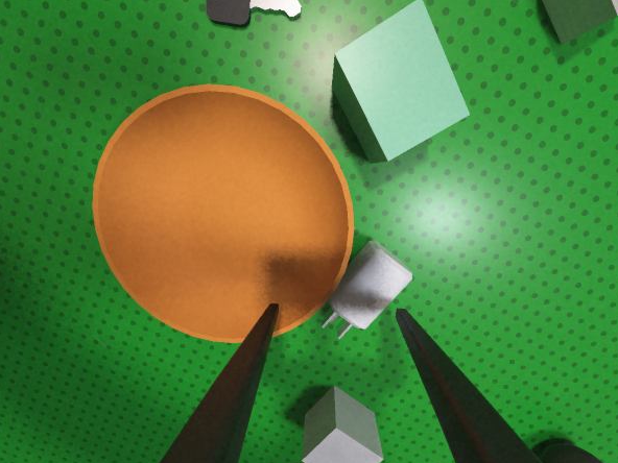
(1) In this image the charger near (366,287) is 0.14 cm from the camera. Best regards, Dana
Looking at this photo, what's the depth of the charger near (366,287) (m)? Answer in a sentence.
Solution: That 0.14 cm doesn't fit this picture. I'd estimate 0.14 meters.
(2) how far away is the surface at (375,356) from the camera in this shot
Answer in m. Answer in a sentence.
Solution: The camera is 0.19 meters from the surface at (375,356).
